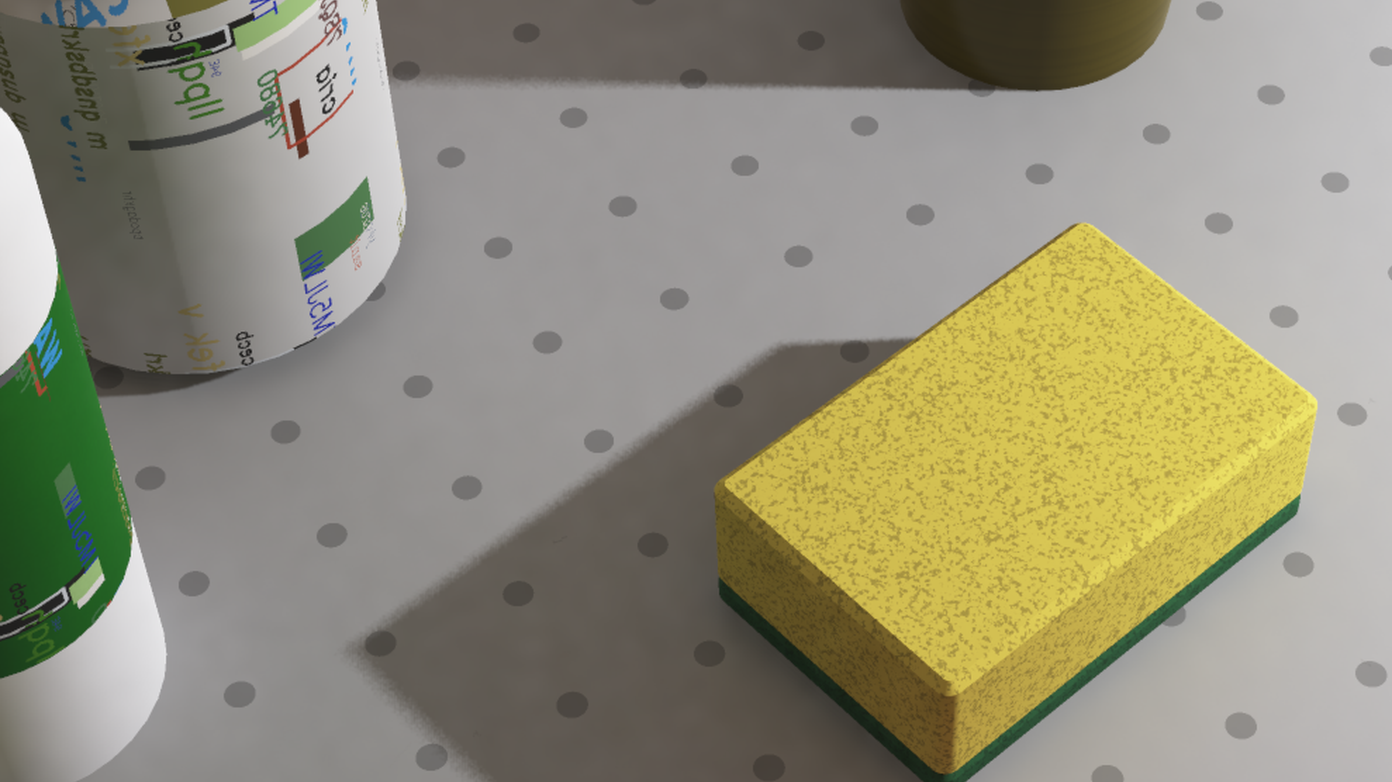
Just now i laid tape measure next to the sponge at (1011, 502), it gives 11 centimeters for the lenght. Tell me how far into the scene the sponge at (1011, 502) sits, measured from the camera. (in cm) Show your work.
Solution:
True span ≈ 11.0 cm (given)
Edge pixels: (797, 667), (1220, 325)
Span in the image = √((1220 − 797)² + (667 − 325)²) = 544 px
Focal length ≈ 3320 px
Depth = focal length × true span ÷ span in the image = 3320 × 11.0 ÷ 544 = 67.1 cm
